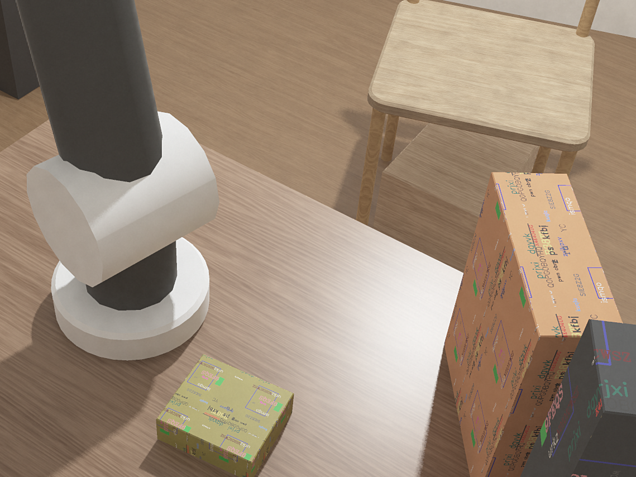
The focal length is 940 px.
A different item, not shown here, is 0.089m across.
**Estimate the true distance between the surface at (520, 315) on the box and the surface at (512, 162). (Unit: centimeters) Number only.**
156.1

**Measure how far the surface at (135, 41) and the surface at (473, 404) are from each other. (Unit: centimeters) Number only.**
37.5

